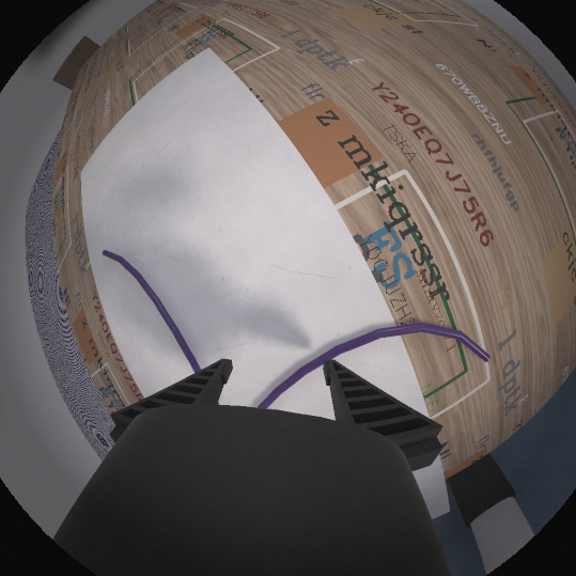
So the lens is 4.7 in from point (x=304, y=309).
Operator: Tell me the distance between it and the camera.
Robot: 4.7 in
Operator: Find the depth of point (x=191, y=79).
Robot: 4.8 in
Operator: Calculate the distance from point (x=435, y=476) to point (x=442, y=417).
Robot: 3.1 in
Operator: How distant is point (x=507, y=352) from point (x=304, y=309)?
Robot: 6 in
